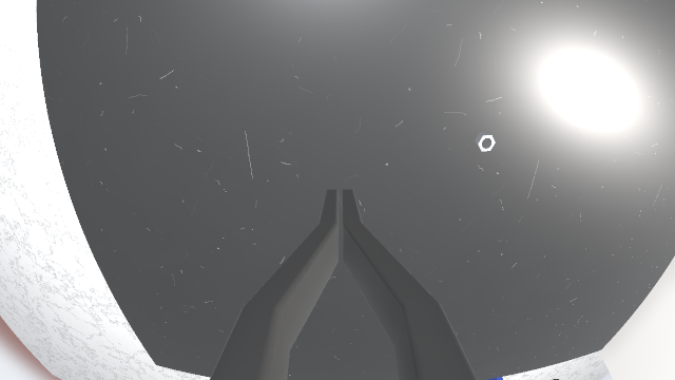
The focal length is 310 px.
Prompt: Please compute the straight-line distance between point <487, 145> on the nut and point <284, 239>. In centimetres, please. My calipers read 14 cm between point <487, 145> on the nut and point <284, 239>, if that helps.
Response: 14

